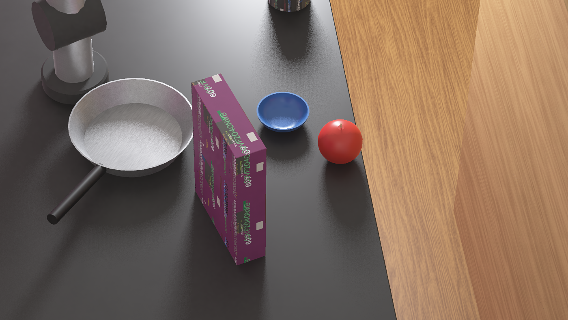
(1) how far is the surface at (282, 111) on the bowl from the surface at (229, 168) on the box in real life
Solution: About 0.43m
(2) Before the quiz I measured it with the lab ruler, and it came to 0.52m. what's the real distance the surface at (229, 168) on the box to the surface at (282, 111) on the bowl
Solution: 0.52m
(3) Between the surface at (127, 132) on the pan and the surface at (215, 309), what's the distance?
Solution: About 0.55m
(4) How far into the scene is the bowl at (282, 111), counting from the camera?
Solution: About 4.13m
